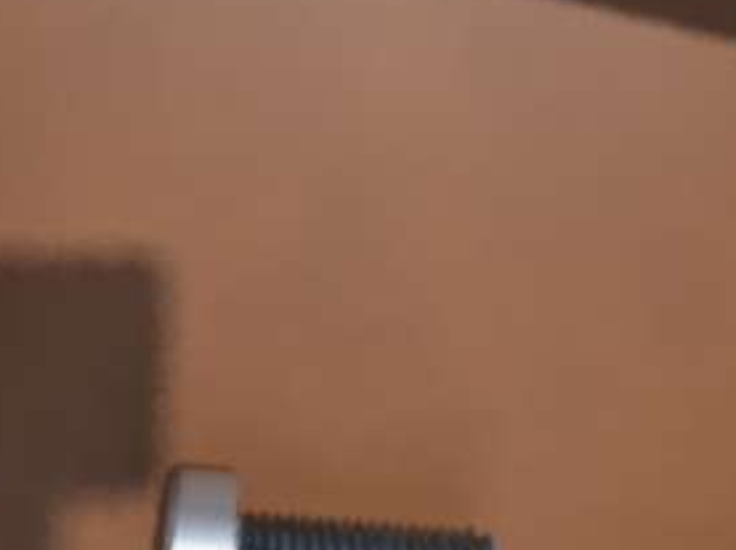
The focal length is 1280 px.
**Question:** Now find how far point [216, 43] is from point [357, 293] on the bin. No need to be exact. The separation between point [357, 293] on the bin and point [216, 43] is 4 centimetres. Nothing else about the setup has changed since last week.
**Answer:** 4 centimetres.

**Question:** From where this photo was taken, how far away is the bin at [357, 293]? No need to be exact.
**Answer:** About 18 centimetres.

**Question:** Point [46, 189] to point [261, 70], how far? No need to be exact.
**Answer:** About 3 centimetres.

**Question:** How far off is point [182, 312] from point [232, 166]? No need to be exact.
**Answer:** About 2 centimetres.

